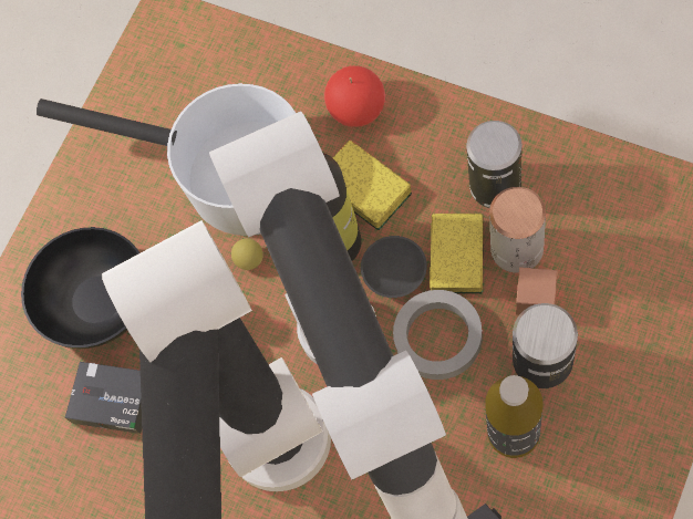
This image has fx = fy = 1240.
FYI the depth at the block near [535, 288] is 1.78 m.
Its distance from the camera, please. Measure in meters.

No need to estimate: it's 1.78 m.

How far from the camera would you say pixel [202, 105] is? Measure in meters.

The camera is 1.913 m from pixel [202, 105].

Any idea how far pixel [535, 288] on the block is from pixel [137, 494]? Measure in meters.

I get 0.645 m.

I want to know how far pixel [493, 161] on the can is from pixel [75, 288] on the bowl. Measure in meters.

0.667 m

